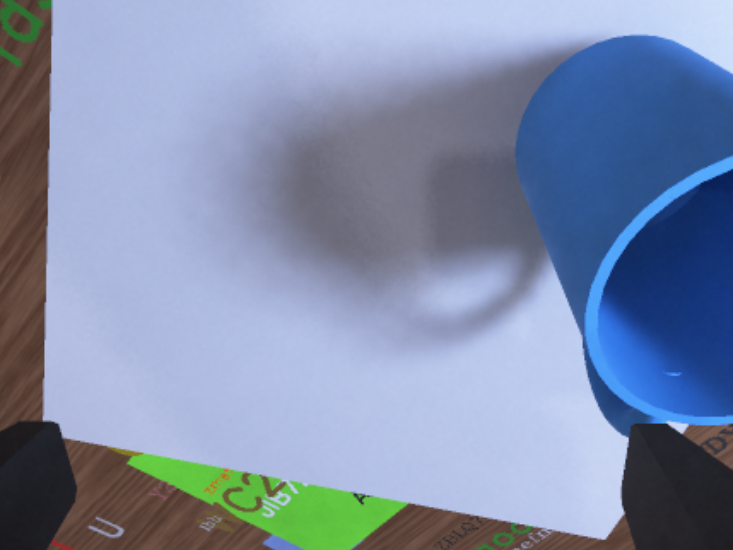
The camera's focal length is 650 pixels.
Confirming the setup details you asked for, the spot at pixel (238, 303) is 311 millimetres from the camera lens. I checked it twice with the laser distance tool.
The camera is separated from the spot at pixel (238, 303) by 311 millimetres.
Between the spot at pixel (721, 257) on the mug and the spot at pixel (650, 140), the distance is 95 millimetres.
